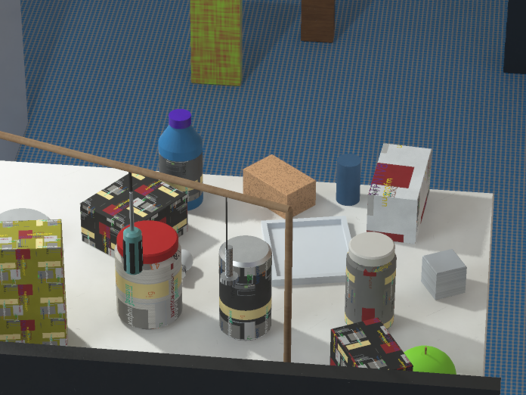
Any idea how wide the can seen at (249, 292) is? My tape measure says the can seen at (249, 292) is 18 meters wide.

18 meters can't be right. It looks like about 0.07 meters.

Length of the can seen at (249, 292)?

0.13 meters

